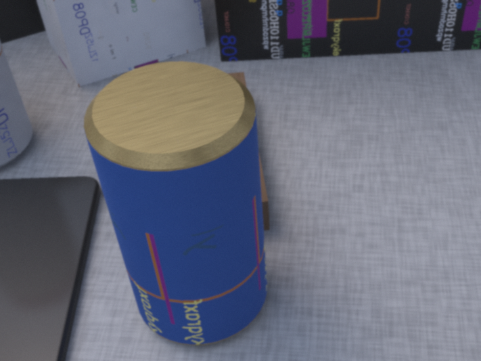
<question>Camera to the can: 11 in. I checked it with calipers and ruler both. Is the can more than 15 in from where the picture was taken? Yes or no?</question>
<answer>No</answer>
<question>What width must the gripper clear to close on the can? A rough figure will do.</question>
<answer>Roughly 3 in</answer>
